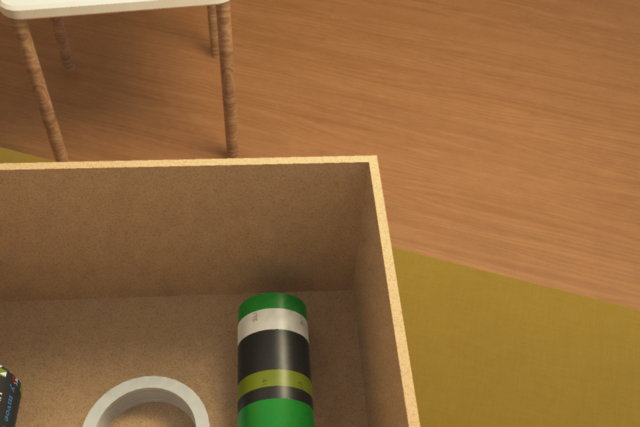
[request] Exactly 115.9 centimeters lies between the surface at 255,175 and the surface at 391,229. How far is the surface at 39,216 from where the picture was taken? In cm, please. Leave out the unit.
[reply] 60.4
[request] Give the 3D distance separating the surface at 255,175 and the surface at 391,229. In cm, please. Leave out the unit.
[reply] 115.9
